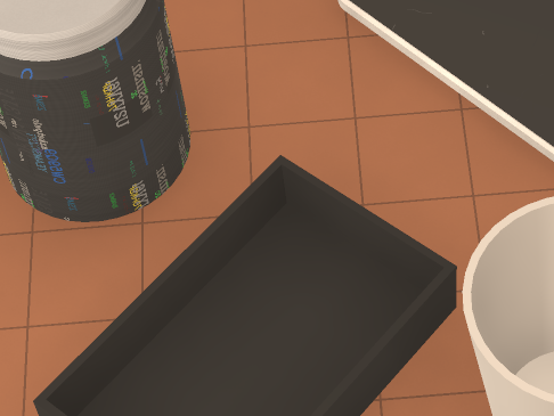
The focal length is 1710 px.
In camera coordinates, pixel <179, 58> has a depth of 78.2 cm.
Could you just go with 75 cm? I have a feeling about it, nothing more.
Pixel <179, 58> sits 78.2 cm from the camera.
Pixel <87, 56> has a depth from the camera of 64.8 cm.
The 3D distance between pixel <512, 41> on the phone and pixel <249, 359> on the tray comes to 19.4 cm.
